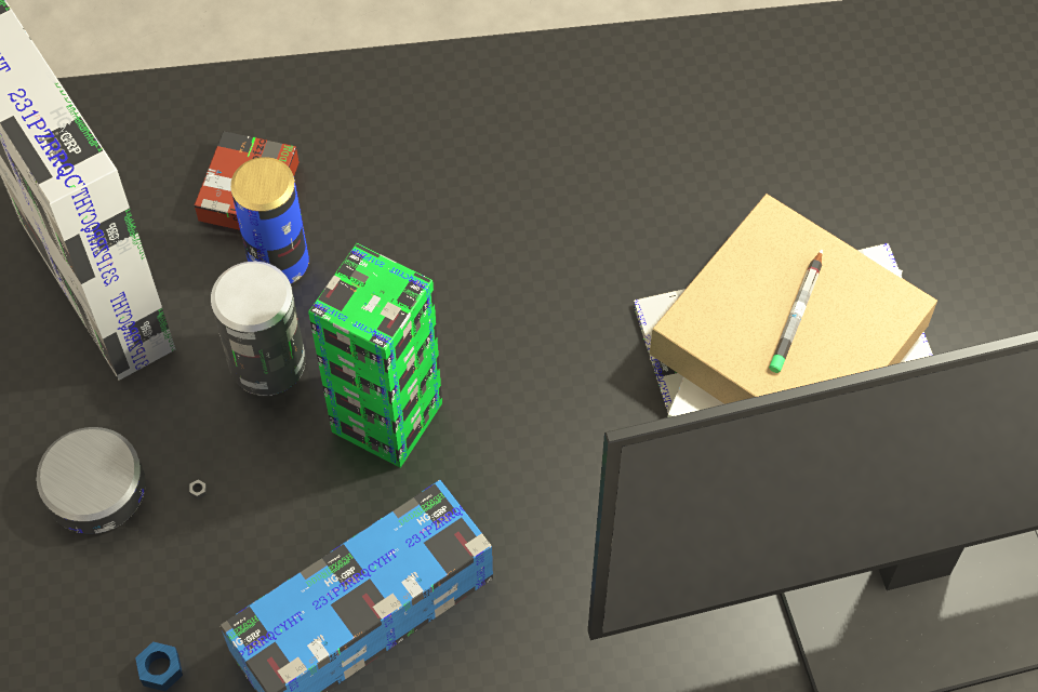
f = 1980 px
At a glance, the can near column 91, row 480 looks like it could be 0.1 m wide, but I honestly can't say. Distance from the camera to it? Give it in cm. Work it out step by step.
True size ≈ 8.3 cm
Endpoints: (45, 503), (138, 457)
Apparent size = √((138 − 45)² + (503 − 457)²) = 104 px
Depth = focal length × true size ÷ apparent size = 1980 × 8.3 ÷ 104 = 158.0 cm
